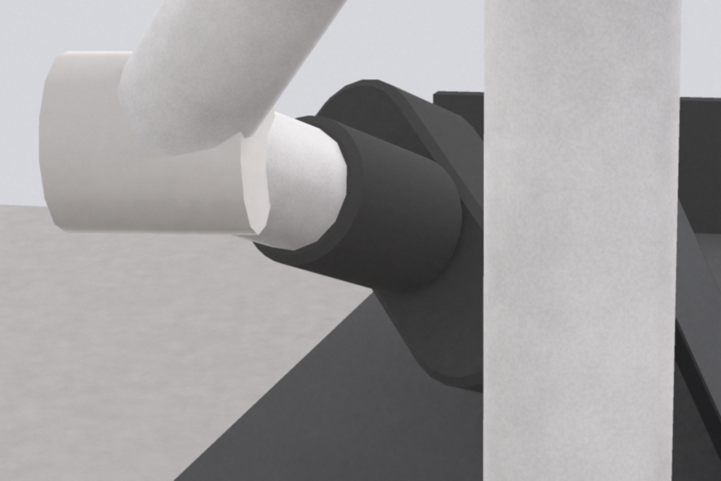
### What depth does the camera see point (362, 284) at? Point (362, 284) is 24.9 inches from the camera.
The depth is 24.9 inches.

